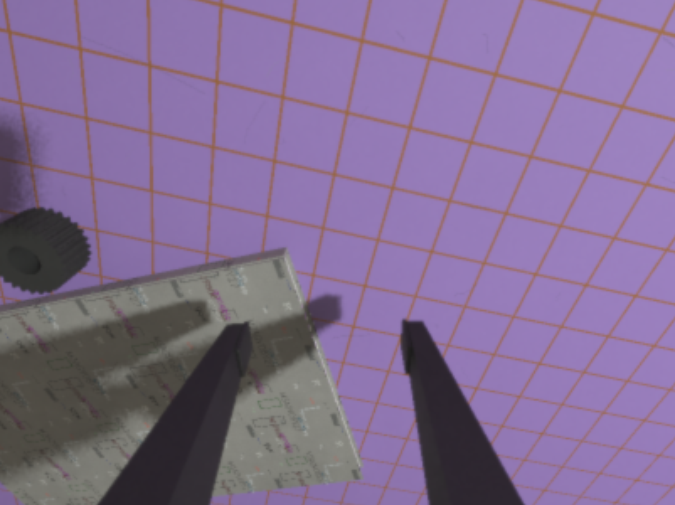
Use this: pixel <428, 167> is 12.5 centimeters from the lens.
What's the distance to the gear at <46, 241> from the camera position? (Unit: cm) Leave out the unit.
13

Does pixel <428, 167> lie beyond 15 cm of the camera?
No.

